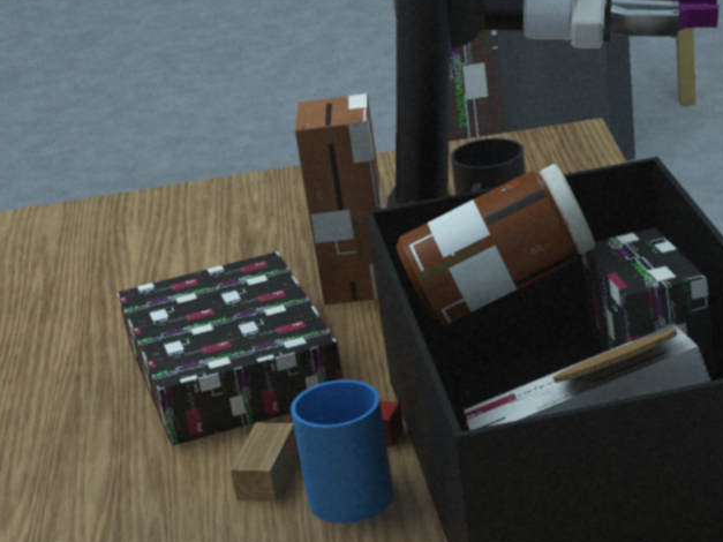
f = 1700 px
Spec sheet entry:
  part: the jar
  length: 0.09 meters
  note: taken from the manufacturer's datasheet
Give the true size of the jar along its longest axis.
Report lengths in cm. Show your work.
True size = 9.0 cm (given)
So the length is 9.0 cm.
